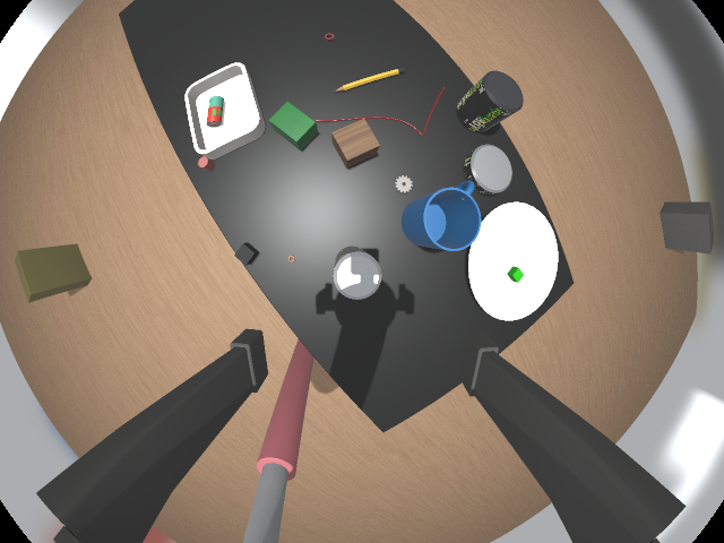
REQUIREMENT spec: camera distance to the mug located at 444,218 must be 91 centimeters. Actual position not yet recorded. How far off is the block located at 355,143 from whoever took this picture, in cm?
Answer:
34.7 centimetres.
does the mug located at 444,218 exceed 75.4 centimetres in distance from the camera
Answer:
no
